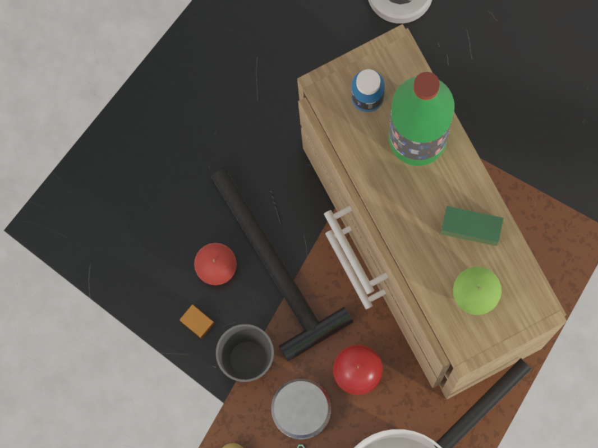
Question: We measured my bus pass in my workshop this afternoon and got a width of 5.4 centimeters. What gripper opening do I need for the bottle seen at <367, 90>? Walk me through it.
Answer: Distance from the camera ≈ 261.7 cm
Edge pixels: (351, 90), (384, 90)
Size in the image = 384 − 351 = 33 px
Focal length ≈ 2060 px
Physical size = distance from the camera × size in the image ÷ focal length = 261.7 × 33 ÷ 2060 = 4.2 cm
